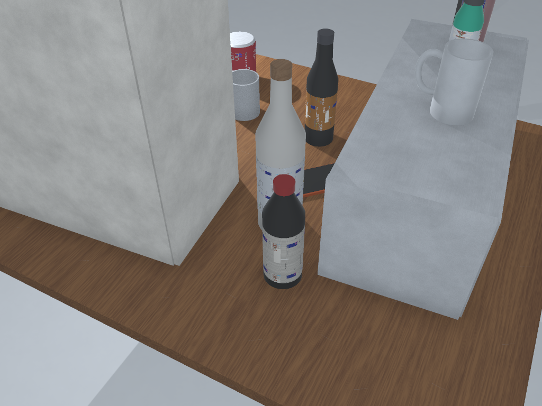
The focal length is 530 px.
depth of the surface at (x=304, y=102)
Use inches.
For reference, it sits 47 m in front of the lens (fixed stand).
I think there's been a mix-up: it looks like 47in, not 47 m.
